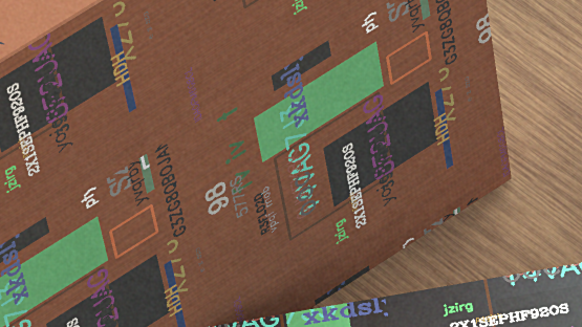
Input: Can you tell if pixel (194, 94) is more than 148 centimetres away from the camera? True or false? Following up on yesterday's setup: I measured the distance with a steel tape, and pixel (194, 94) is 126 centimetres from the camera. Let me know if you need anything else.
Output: False.
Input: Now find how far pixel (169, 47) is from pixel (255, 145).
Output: 6 centimetres.
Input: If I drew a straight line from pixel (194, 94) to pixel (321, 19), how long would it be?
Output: 4 centimetres.
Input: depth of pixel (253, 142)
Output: 129 centimetres.
